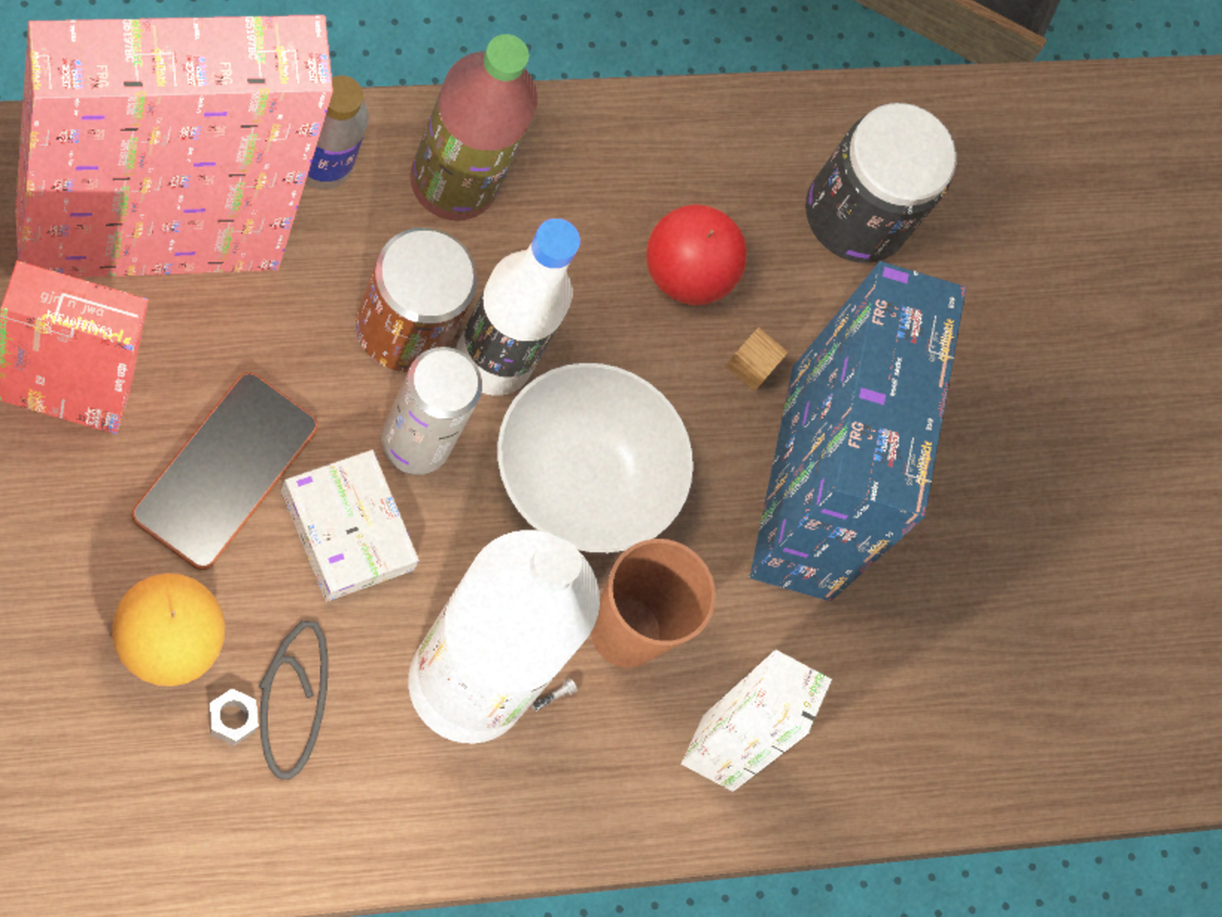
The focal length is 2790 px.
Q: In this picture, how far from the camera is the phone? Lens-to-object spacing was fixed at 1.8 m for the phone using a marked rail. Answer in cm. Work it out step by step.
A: Depth ≈ 180.0 cm (given)
Answer: 180.0 cm
